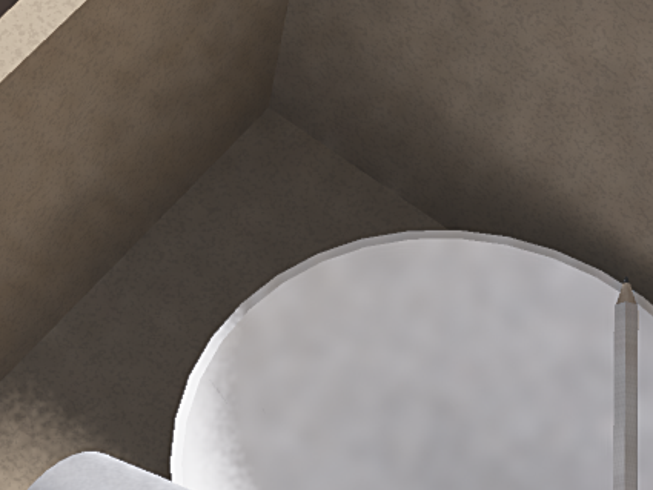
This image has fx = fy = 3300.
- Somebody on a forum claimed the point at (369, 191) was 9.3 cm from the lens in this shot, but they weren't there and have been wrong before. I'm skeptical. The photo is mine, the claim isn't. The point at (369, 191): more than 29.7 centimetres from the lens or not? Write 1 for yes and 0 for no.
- 1
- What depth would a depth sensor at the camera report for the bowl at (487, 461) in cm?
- ~100 centimetres
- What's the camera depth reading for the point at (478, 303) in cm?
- ~100.3 centimetres
